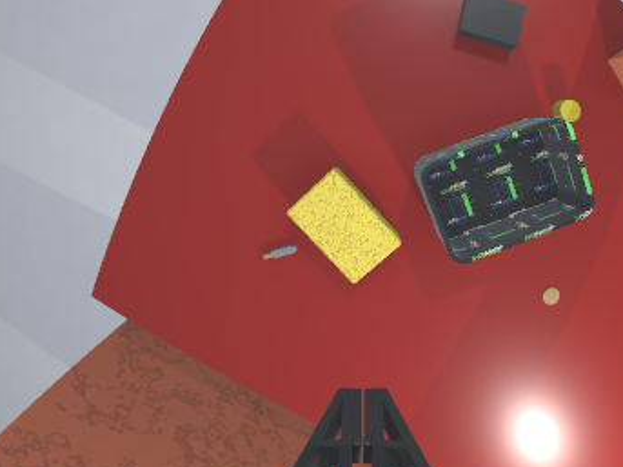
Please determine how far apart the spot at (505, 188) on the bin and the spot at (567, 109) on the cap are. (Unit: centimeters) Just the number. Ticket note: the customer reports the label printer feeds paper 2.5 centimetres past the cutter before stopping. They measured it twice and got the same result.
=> 11
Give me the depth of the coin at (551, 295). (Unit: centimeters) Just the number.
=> 49
